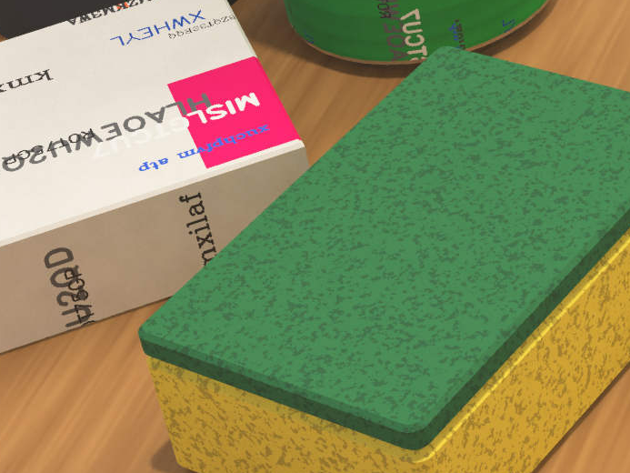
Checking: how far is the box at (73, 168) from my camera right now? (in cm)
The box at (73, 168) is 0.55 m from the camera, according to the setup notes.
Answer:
Using the given value, 55 cm.
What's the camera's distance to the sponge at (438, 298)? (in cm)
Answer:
The camera is 47.9 cm from the sponge at (438, 298).
